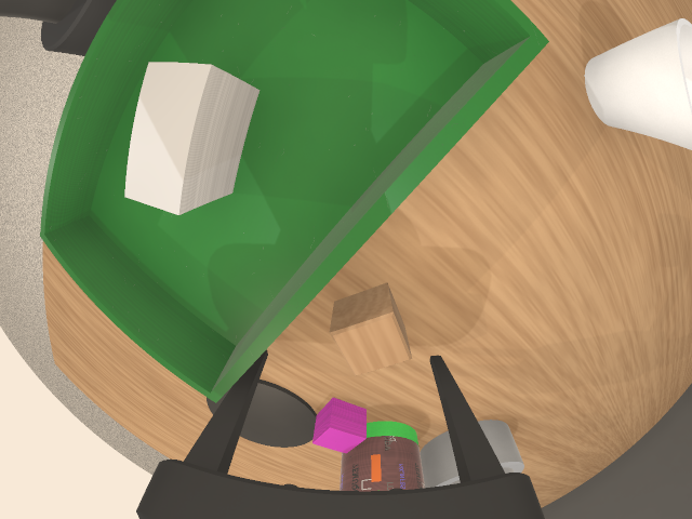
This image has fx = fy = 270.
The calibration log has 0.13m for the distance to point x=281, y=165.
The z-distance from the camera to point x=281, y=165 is 0.13m.
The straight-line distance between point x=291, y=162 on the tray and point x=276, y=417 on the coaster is 0.204m.
